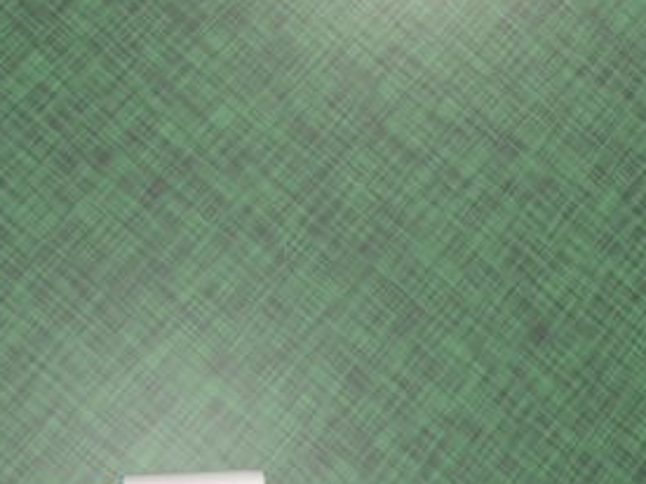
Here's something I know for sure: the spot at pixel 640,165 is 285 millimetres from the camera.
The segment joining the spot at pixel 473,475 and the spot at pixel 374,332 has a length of 45 millimetres.
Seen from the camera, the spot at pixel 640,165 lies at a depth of 285 millimetres.
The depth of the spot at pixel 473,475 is 263 millimetres.
